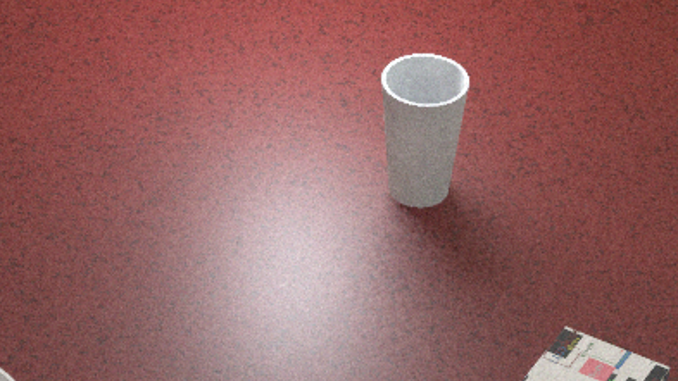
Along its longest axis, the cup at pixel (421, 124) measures 0.12m.
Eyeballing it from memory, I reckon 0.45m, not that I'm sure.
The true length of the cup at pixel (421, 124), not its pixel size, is 0.12m.
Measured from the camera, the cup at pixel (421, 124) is 2.44m away.
